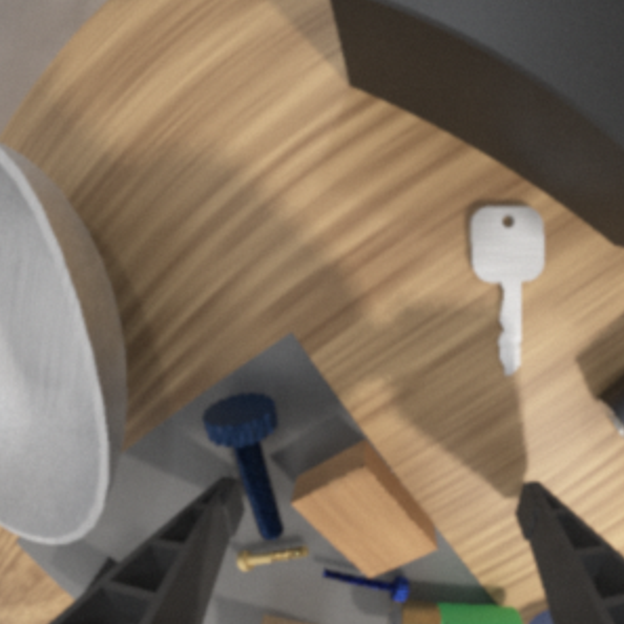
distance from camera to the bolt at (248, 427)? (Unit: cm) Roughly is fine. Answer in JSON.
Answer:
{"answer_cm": 11}
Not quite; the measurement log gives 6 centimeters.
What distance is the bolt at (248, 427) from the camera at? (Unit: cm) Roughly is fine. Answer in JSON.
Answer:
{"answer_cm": 6}
